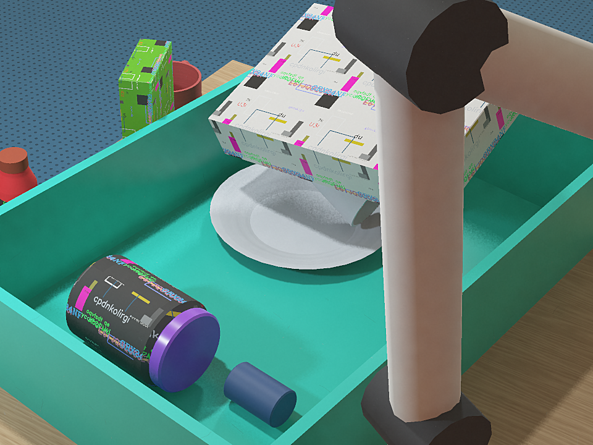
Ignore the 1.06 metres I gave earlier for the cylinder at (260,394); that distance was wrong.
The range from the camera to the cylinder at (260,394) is 1.007 metres.
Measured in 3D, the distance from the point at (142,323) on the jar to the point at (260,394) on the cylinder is 0.122 metres.
